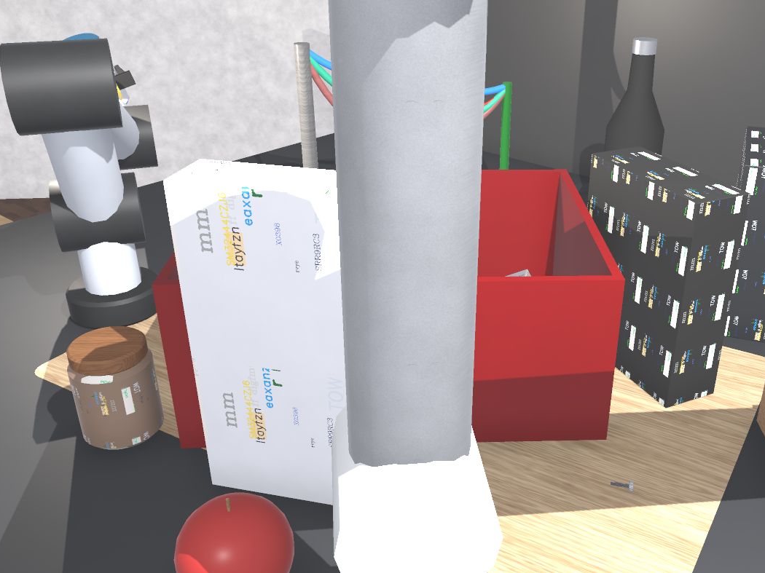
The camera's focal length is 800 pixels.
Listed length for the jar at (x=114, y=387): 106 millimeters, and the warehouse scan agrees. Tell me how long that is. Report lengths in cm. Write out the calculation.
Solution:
Actual size ≈ 10.6 cm, as given
No estimate is needed, so the answer is 10.6 cm.
